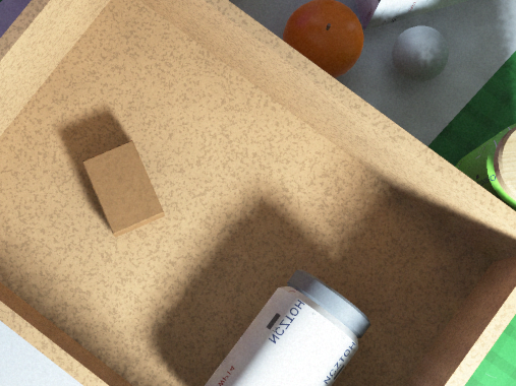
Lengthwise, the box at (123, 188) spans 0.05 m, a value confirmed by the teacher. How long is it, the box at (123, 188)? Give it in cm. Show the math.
True span = 5.0 cm (given)
There's nothing to calculate: the length is 5.0 cm.
